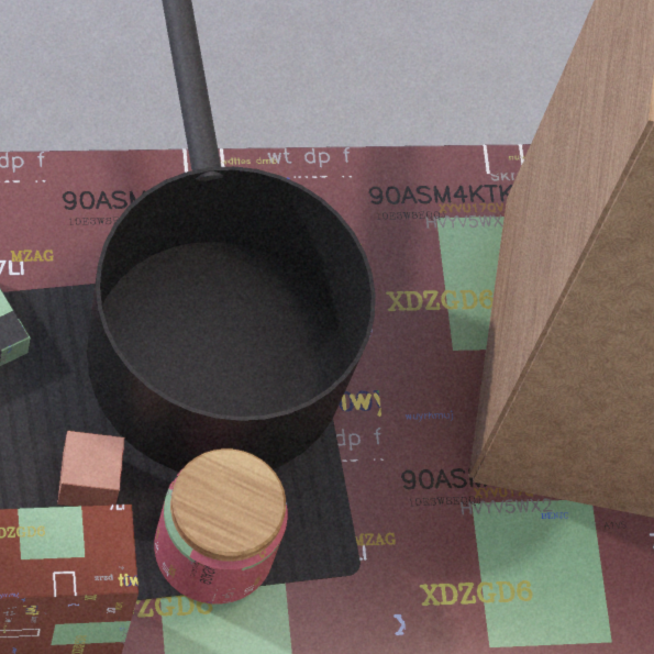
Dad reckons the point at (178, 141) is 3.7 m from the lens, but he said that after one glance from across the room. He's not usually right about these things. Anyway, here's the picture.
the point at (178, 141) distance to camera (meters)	2.94
